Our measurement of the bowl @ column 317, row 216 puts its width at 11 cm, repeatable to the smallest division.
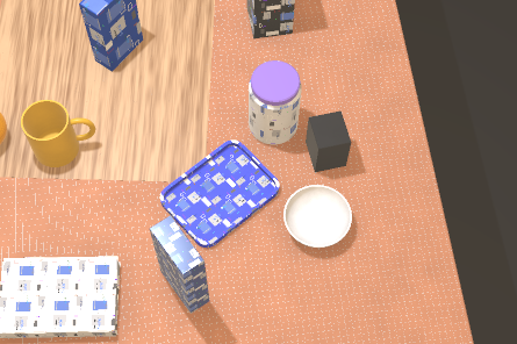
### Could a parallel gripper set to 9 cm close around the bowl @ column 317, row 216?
no

